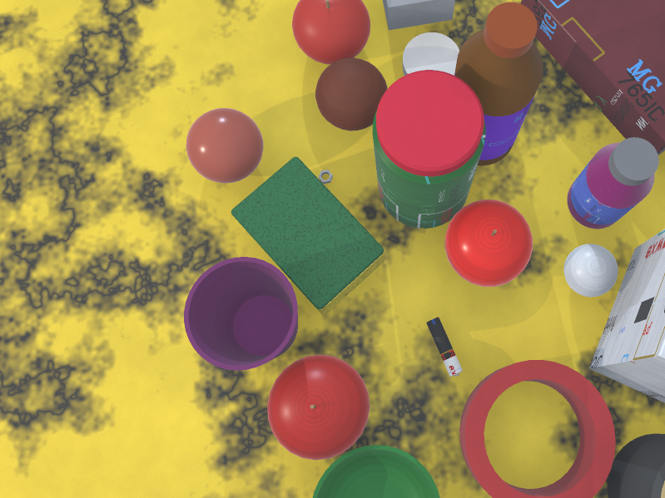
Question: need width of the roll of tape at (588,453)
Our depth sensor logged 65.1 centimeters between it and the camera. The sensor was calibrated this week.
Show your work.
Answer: Depth = 65.1 cm (given)
Endpoints: (481, 380), (595, 494)
Apparent span = sqrt((595 - 481)**2 + (494 - 380)**2) = 161 px
Focal length ~ 760 px
True span = depth * apparent span / focal length = 65.1 * 161 / 760 = 13.8 cm
